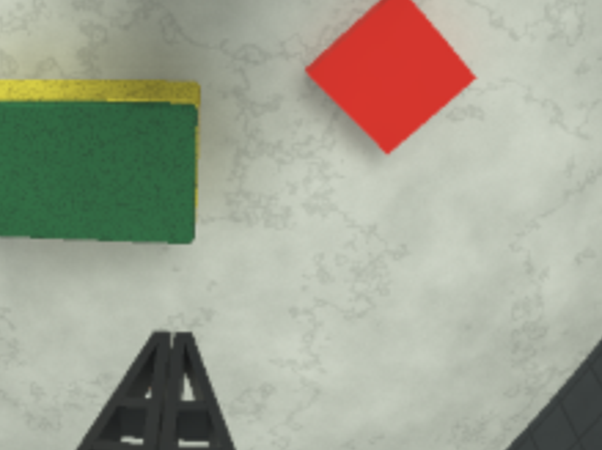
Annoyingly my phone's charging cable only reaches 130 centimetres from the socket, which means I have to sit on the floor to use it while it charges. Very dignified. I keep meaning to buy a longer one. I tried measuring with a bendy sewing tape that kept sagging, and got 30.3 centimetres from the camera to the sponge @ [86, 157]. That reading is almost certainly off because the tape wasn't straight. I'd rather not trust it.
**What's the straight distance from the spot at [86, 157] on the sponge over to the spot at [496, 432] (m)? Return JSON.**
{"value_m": 0.334}

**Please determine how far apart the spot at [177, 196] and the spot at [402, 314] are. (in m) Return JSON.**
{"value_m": 0.153}

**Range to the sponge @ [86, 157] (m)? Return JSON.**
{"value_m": 0.234}

